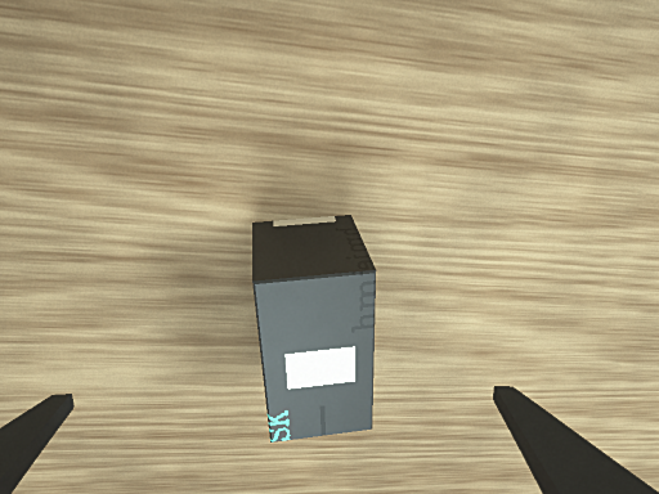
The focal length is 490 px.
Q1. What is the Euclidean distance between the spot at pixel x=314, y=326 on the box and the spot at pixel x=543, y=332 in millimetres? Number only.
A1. 146

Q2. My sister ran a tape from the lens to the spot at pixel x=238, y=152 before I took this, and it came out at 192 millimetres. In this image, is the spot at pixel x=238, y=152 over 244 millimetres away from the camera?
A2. No.

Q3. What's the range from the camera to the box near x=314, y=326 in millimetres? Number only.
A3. 174

